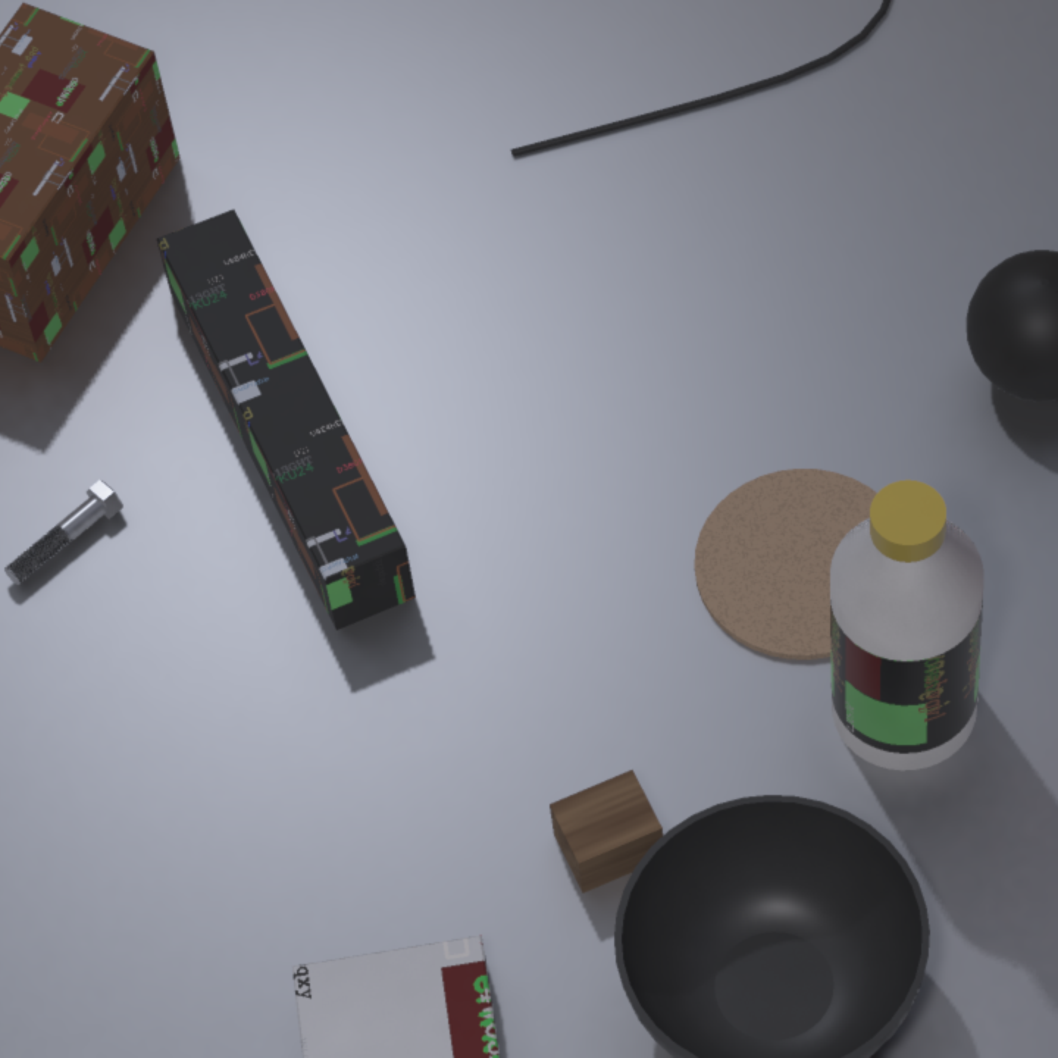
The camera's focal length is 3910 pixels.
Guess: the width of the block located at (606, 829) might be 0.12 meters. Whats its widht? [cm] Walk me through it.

Depth ≈ 159.7 cm
Endpoints: (561, 850), (653, 811)
Size in pixels = √((653 − 561)² + (850 − 811)²) = 100 px
Real size = depth × size in pixels / focal length = 159.7 × 100 / 3910 = 4.1 cm
